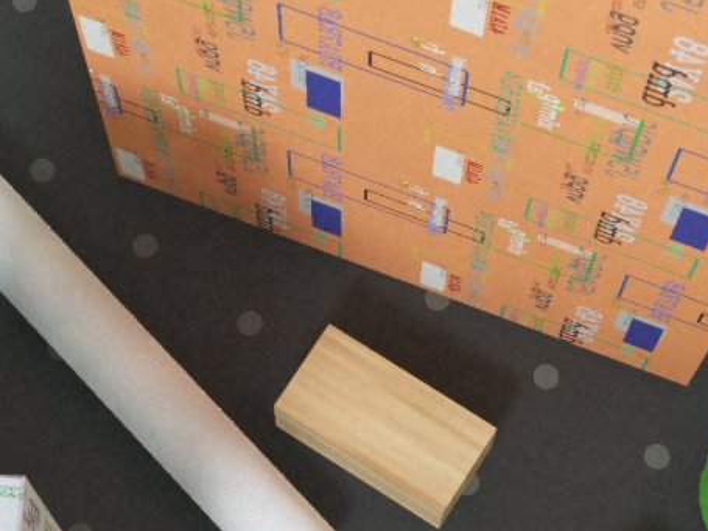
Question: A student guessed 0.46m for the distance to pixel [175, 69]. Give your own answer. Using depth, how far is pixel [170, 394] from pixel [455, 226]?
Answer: 0.104m

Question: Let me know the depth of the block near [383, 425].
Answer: 0.671m

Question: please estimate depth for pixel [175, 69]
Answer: 0.608m

